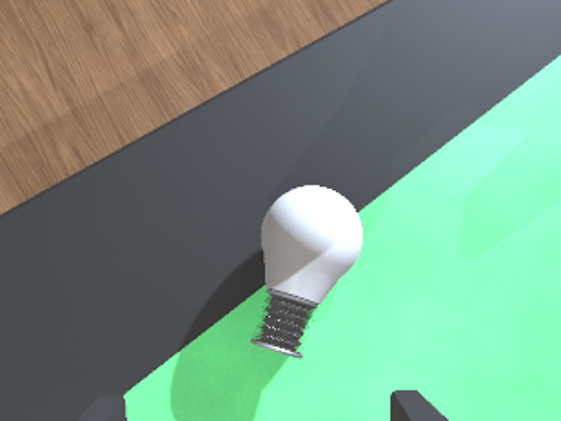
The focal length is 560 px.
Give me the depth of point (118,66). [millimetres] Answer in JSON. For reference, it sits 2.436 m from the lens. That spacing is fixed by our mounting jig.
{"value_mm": 2436}

